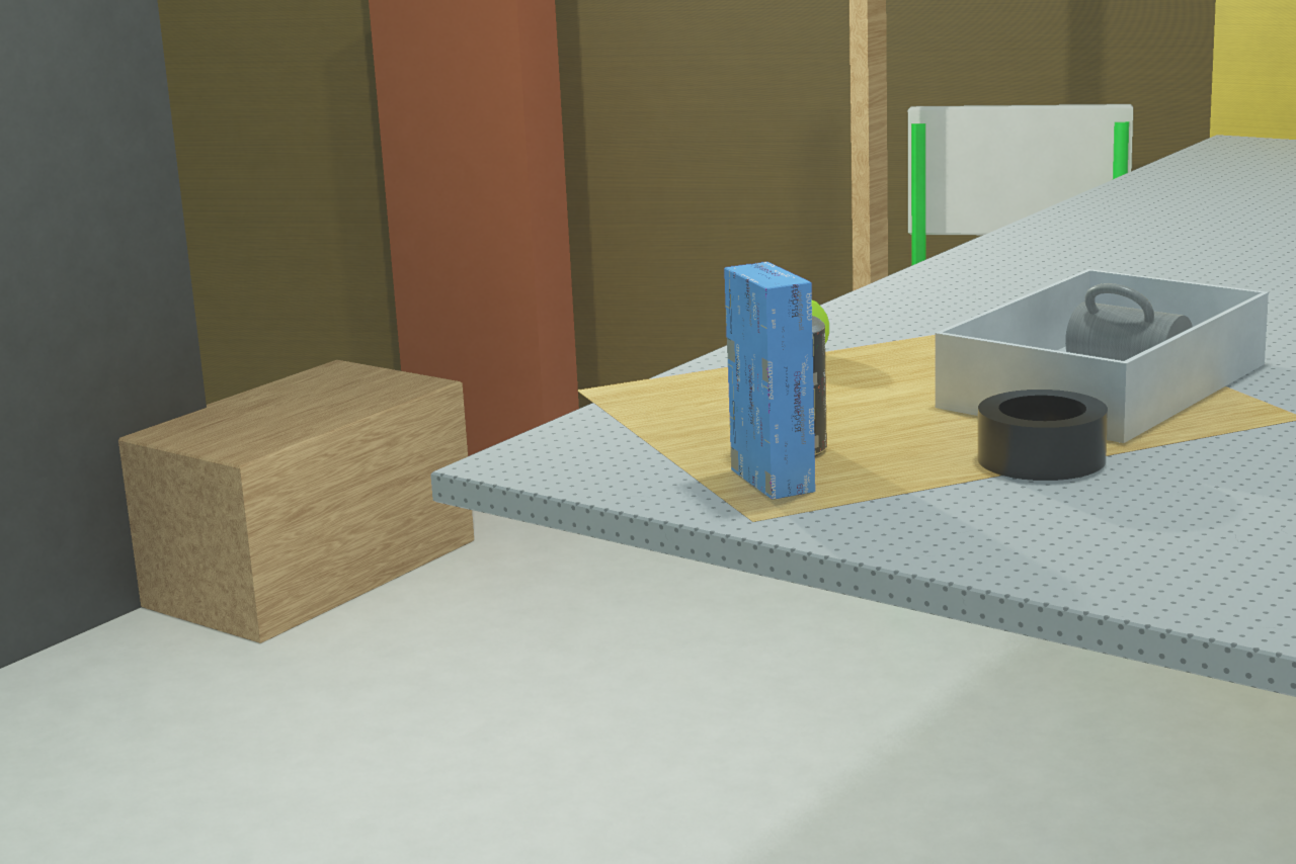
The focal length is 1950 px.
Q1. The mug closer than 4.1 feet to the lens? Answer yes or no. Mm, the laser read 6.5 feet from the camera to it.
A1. No

